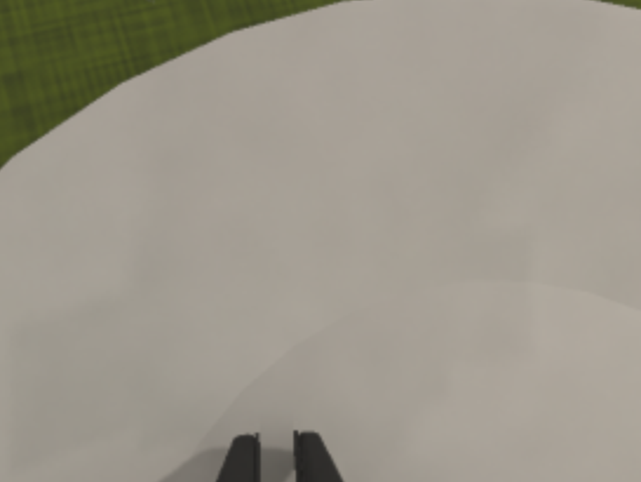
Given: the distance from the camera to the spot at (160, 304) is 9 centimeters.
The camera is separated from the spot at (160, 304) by 9 centimeters.
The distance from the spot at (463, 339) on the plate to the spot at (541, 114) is 5 centimeters.
